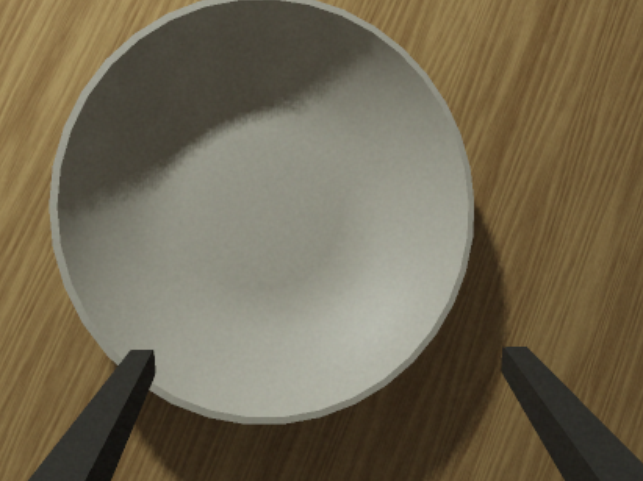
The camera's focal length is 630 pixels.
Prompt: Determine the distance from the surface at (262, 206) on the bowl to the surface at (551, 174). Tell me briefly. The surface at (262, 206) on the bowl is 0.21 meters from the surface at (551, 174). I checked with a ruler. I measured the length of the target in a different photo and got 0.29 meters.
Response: Using the given value, 0.21 meters.

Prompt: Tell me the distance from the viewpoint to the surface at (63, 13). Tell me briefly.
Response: 0.355 meters from the camera.

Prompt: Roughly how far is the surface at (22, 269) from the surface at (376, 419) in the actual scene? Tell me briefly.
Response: 0.234 meters

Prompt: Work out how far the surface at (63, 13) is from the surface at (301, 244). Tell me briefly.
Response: Straight line: 0.198 meters.

